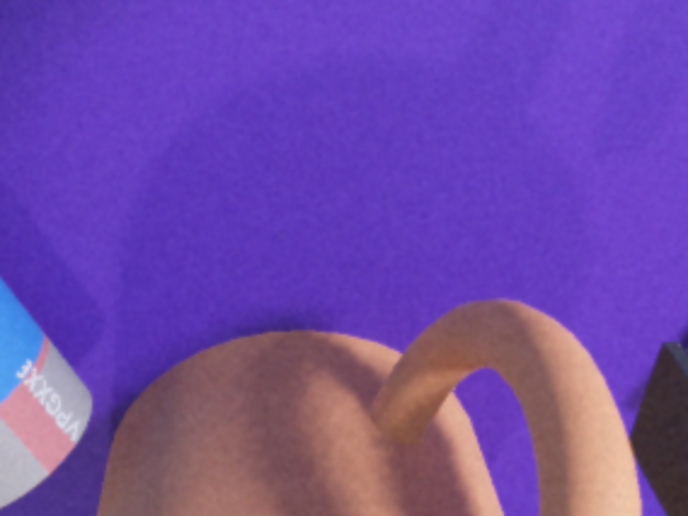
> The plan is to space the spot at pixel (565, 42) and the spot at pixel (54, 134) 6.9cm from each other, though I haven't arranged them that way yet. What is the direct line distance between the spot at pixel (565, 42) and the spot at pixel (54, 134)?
Approx. 8.2cm.
